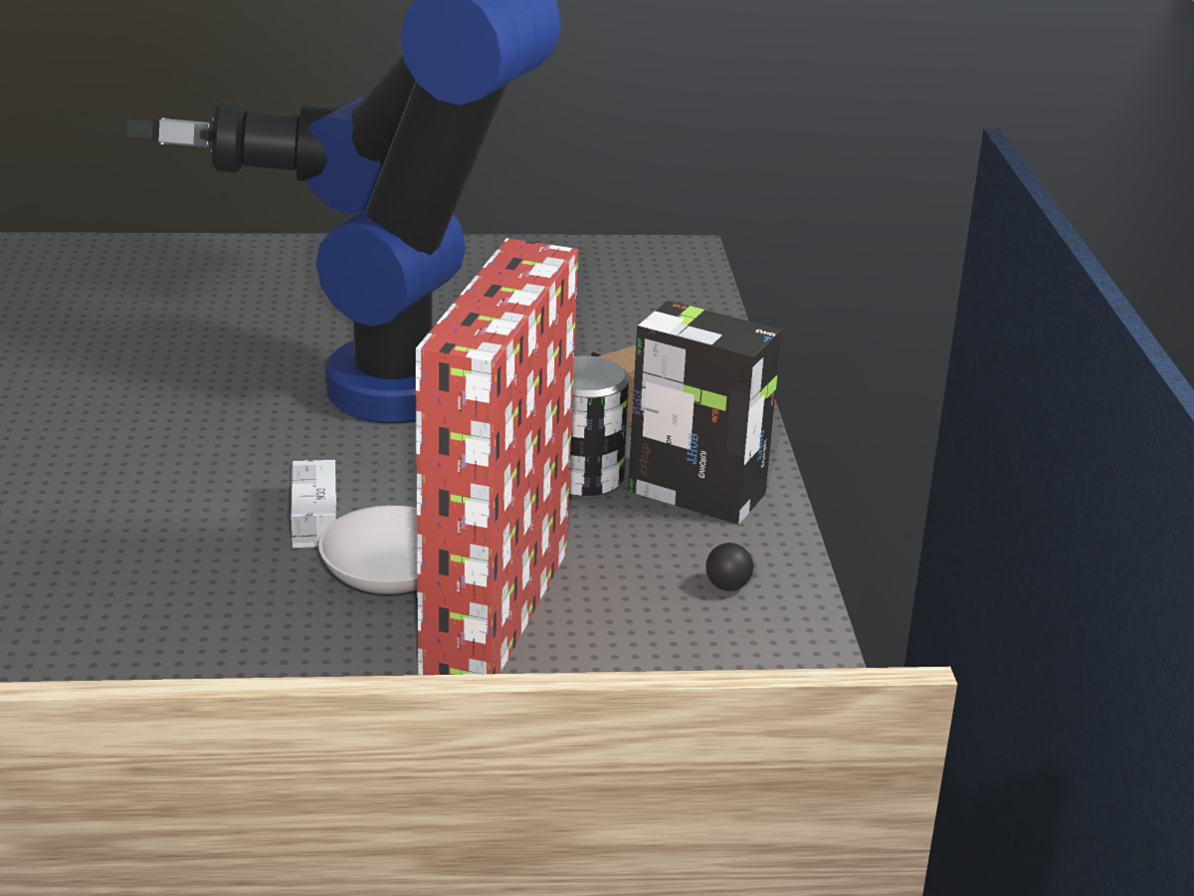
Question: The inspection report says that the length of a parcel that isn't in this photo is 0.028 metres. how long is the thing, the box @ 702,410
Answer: Approx. 0.18 metres.

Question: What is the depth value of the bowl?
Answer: Approx. 1.63 metres.

